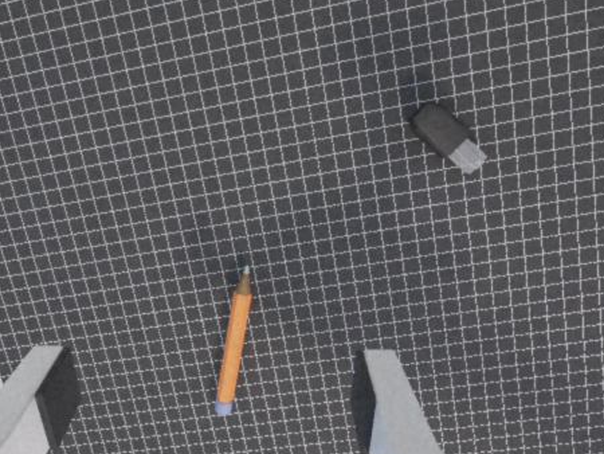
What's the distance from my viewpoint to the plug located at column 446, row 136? around 8.6 inches
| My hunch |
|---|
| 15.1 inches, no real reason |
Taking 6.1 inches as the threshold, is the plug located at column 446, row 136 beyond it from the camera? yes
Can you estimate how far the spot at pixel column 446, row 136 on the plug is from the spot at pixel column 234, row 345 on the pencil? around 6.2 inches
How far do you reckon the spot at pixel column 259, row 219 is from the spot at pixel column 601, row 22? around 7.5 inches
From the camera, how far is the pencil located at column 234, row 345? around 9.8 inches
